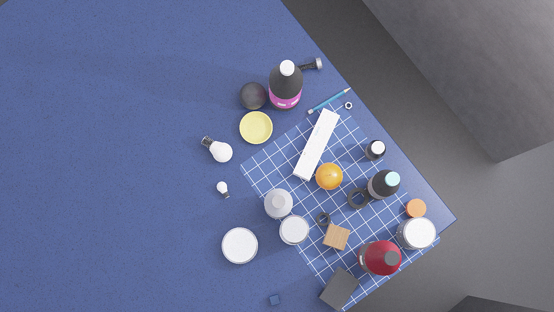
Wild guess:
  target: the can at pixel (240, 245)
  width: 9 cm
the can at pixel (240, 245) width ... 8 cm
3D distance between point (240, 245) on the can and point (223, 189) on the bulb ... 14 cm
